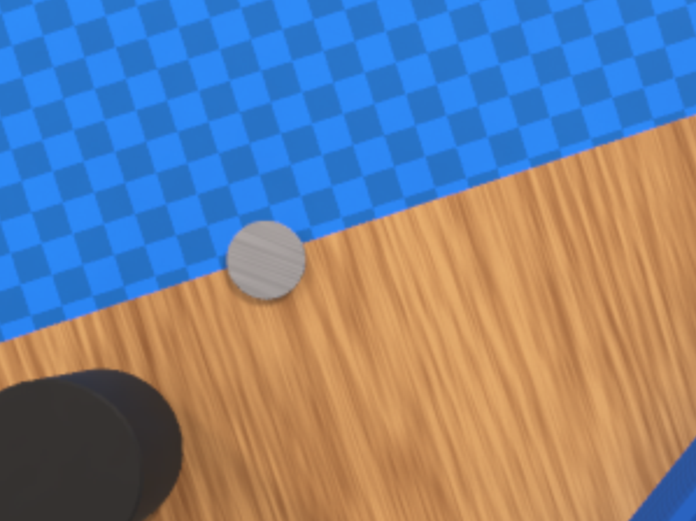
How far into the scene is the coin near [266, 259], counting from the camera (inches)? 10.4
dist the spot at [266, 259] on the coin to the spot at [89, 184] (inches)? 2
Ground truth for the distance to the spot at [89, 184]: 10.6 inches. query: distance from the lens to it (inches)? 10.6
